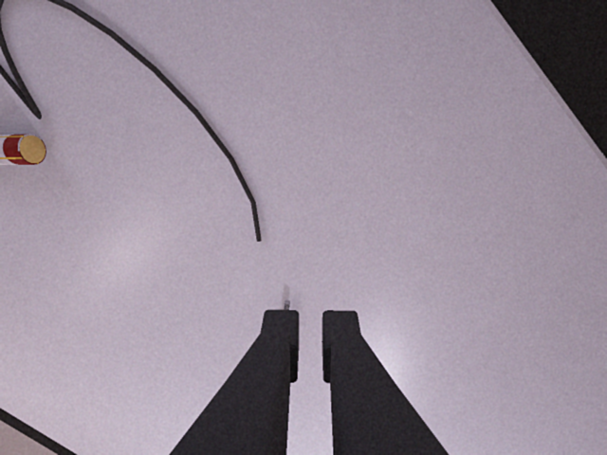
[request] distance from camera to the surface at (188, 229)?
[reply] 25.8 centimeters
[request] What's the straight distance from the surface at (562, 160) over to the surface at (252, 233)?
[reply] 16.5 centimeters
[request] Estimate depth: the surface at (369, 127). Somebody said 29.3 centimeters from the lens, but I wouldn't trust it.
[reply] 18.8 centimeters
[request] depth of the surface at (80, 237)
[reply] 29.2 centimeters
